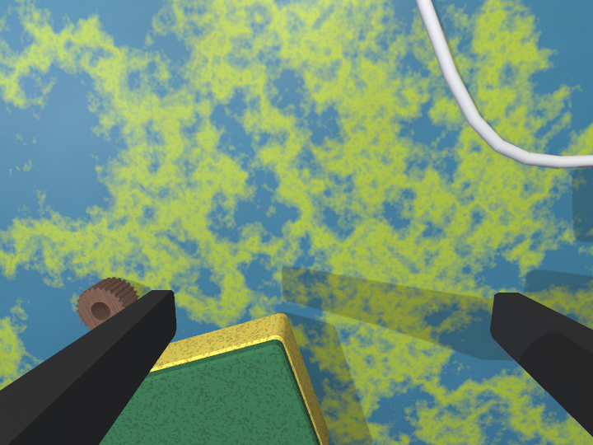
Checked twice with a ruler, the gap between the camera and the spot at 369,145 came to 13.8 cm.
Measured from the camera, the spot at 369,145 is 13.8 cm away.
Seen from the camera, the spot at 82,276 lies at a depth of 15.9 cm.
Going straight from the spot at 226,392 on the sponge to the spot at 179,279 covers 5.5 cm.
